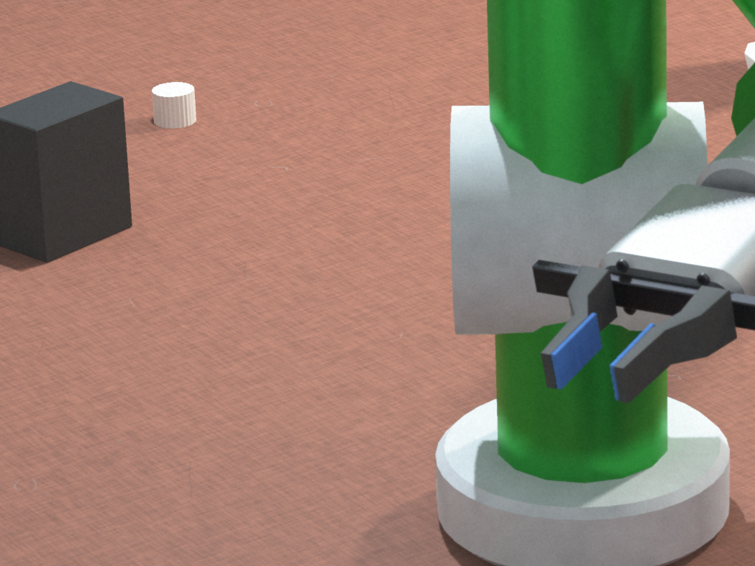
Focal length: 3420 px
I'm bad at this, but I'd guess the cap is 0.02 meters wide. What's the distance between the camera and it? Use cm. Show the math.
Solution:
Physical size ~ 2.4 cm
Opposite edges: (153, 106), (195, 104)
Size in pixels = sqrt((195 - 153)**2 + (106 - 104)**2) = 42 px
Distance = focal length * physical size / size in pixels = 3420 * 2.4 / 42 = 195.4 cm
